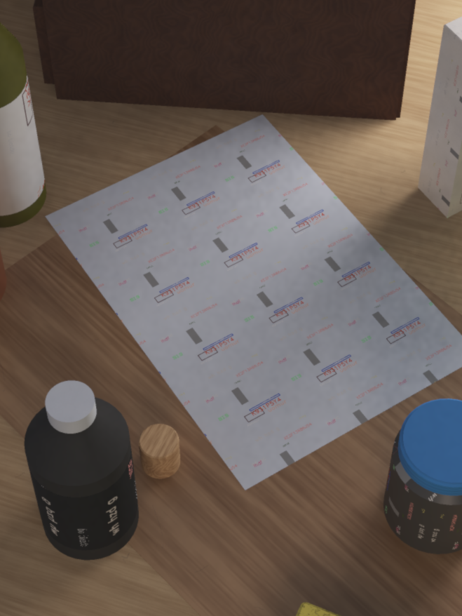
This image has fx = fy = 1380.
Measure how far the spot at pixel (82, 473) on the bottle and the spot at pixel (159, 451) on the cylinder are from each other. roughly 110 mm
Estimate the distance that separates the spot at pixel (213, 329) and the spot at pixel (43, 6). roughly 305 mm
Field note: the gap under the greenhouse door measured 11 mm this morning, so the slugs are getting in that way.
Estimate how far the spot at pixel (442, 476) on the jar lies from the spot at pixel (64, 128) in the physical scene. roughly 487 mm
